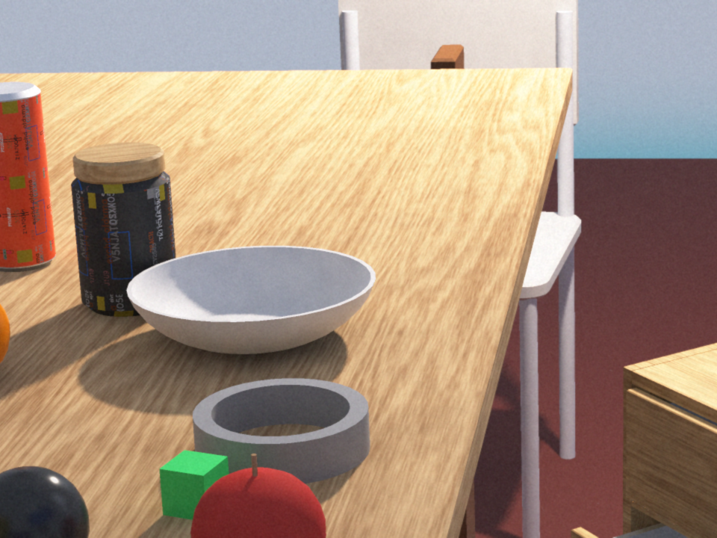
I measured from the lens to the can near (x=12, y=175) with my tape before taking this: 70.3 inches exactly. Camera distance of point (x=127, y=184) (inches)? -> Depth: 64.2 inches.
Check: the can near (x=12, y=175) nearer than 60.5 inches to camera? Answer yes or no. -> no
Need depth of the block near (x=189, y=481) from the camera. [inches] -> The depth is 48.6 inches.
